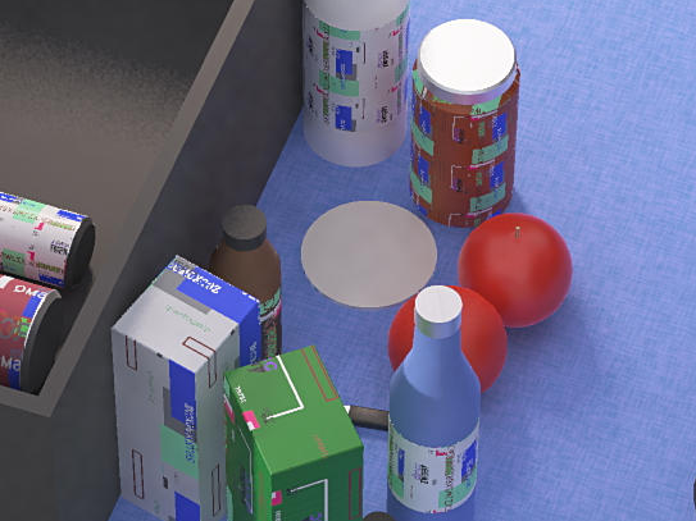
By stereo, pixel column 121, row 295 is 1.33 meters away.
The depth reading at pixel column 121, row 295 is 1.33 meters.
